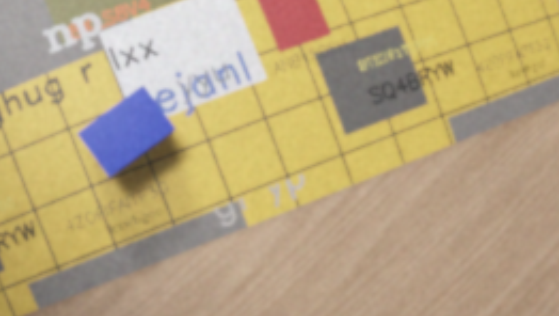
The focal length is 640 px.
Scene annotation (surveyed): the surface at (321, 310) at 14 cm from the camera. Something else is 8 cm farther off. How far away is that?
22 cm
